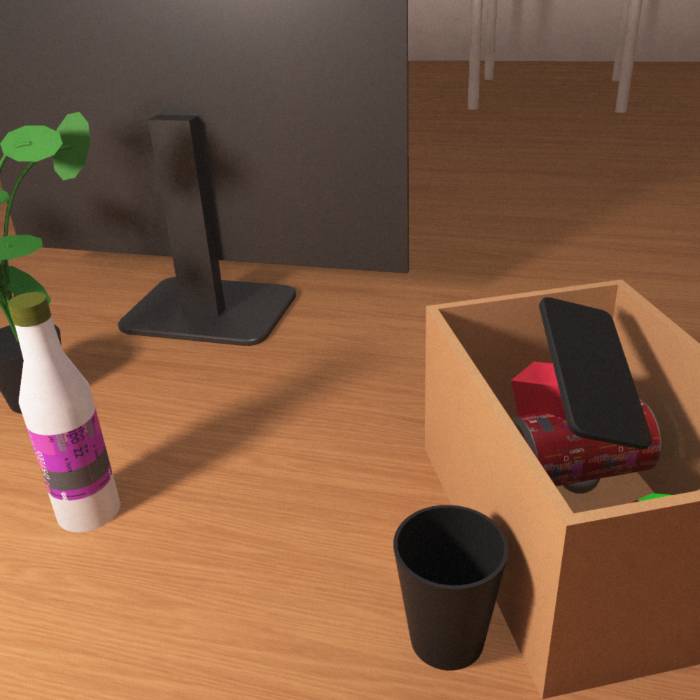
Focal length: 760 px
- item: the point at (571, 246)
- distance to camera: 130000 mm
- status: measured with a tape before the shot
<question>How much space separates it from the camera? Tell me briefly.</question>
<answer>It looks closer to 1236 mm, so I'd double-check that 130000 mm.</answer>
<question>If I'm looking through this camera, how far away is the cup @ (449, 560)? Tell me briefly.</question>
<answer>Approximately 596 mm.</answer>
